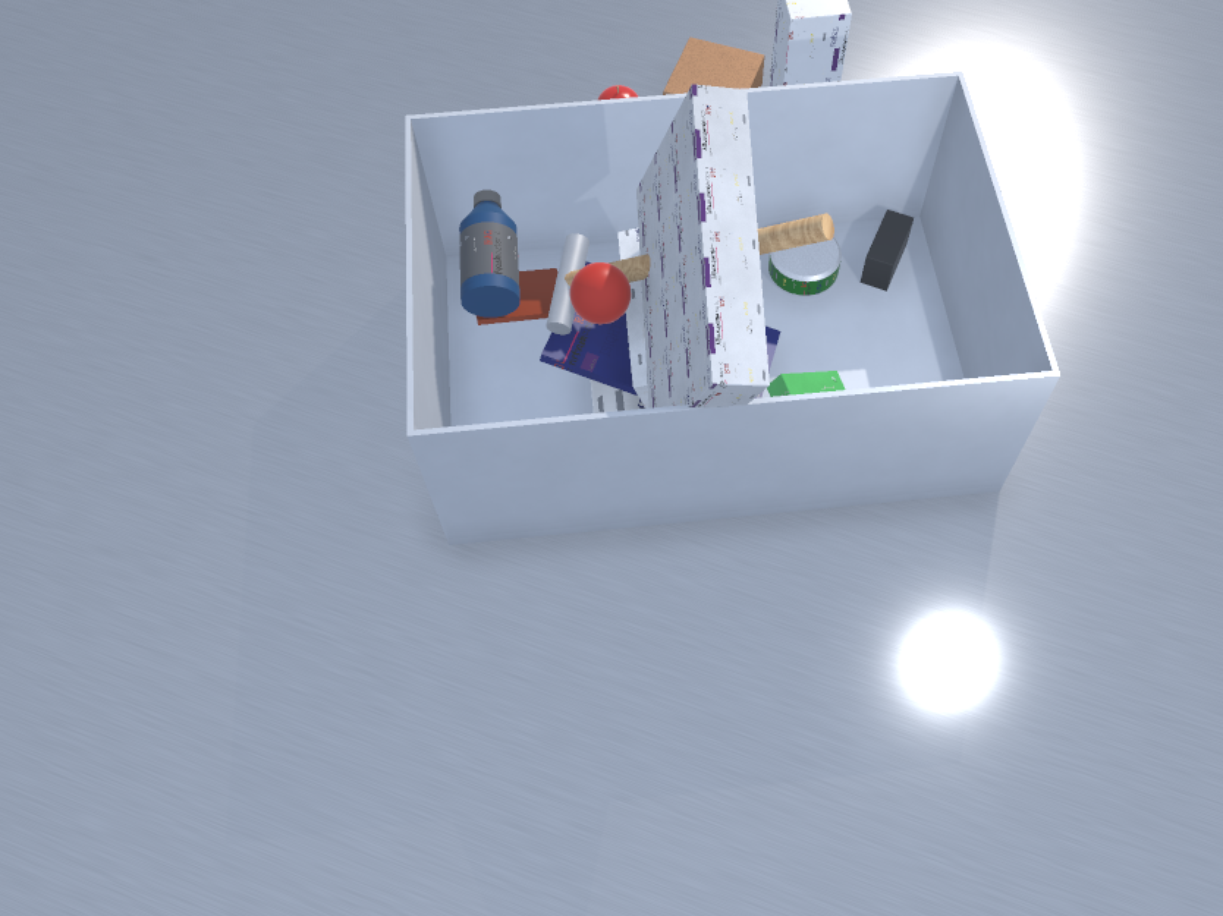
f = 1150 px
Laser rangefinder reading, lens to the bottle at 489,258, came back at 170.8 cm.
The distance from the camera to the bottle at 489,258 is 170.8 cm.
